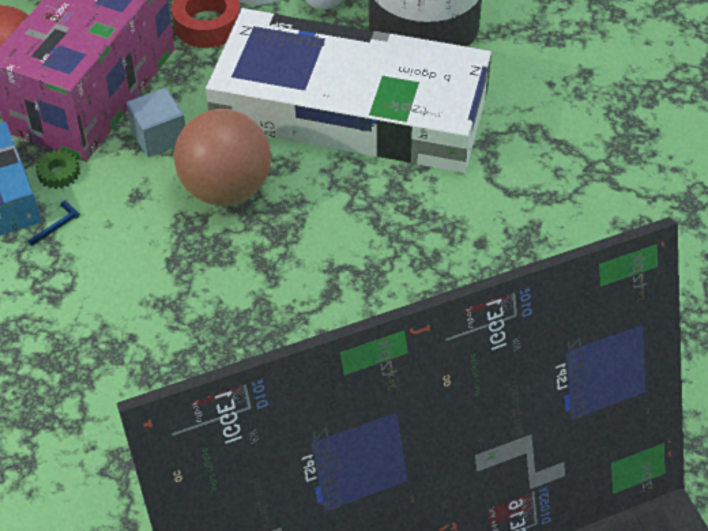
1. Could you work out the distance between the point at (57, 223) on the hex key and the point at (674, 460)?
0.442 m
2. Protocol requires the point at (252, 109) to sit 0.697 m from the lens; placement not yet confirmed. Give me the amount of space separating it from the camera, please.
1.011 m
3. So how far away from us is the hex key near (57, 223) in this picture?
0.975 m
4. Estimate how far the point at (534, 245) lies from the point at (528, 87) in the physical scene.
0.153 m
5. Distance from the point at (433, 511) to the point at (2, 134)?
0.425 m
